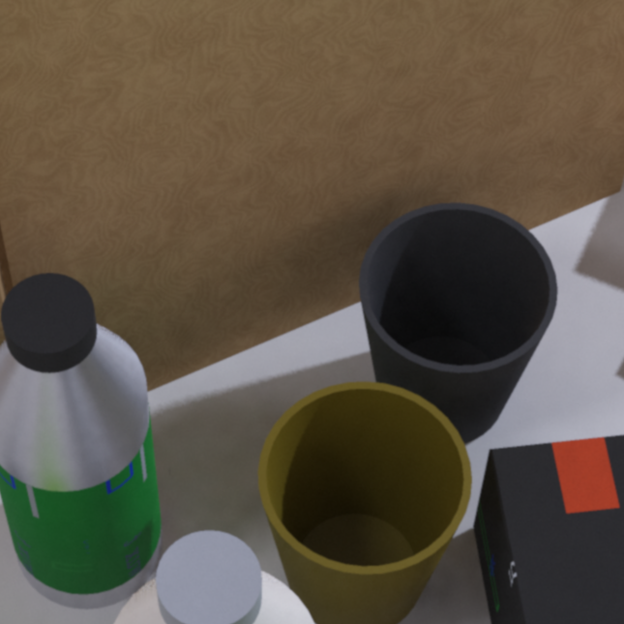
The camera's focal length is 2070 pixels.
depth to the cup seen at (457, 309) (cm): 84.6
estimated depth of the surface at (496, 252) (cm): 81.1
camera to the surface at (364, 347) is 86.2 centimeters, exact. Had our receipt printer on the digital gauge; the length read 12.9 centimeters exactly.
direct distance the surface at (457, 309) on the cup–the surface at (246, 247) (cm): 10.3
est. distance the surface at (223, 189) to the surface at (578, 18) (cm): 14.6
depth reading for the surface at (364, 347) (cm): 86.2
